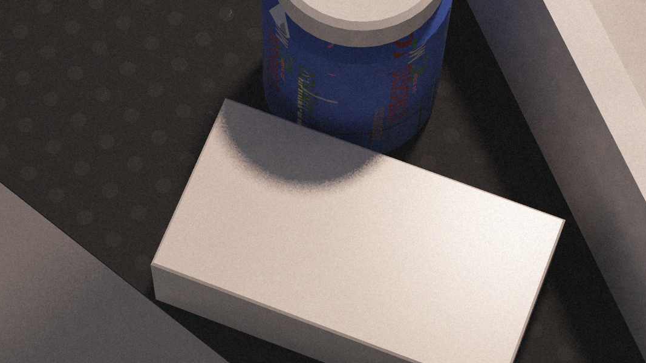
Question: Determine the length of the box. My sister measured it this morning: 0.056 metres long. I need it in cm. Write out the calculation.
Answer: Physical size ~ 5.6 cm (from the question)
Answer: 5.6 cm
